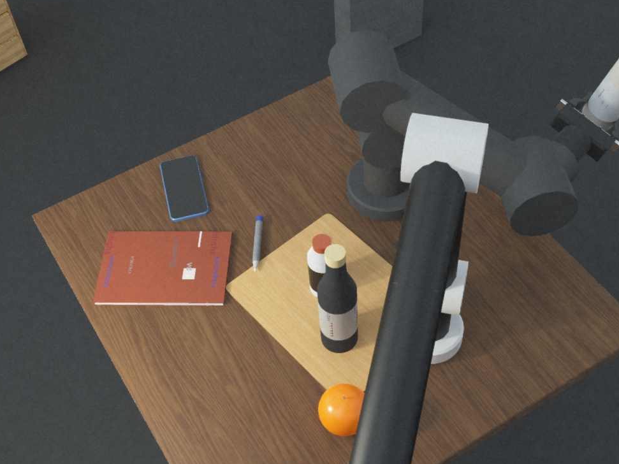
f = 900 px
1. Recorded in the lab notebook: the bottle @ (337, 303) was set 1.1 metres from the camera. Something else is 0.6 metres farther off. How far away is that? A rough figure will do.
1.7 metres
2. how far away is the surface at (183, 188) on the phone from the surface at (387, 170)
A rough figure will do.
roughly 0.3 metres
